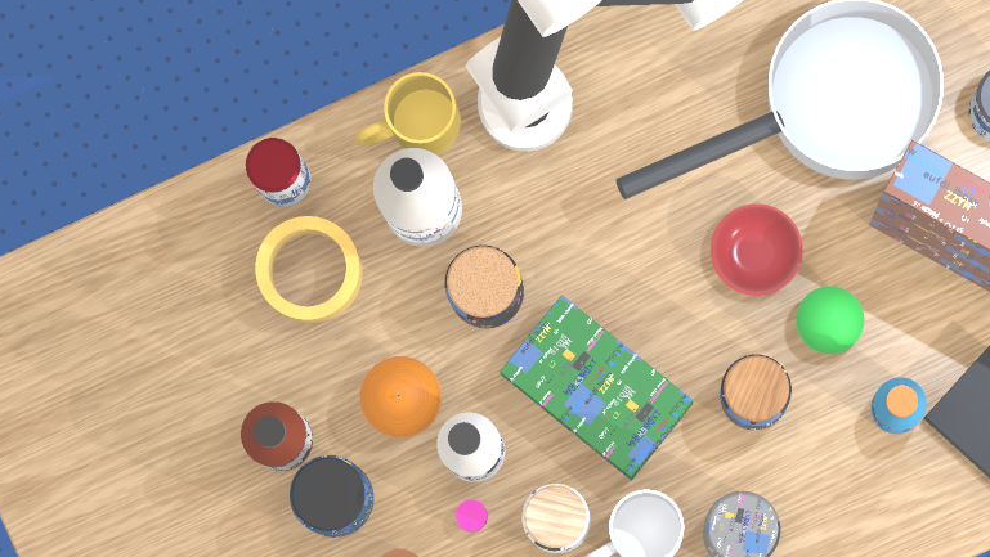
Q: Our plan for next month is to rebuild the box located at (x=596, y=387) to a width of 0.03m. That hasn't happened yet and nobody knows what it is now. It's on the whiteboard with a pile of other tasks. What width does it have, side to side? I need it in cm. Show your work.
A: Distance from the camera ≈ 439.5 cm
Edges: (564, 426), (627, 348)
Size in the image = √((627 − 564)² + (426 − 348)²) = 100 px
Focal length ≈ 4540 px
Real size = distance from the camera × size in the image / focal length = 439.5 × 100 / 4540 = 9.7 cm
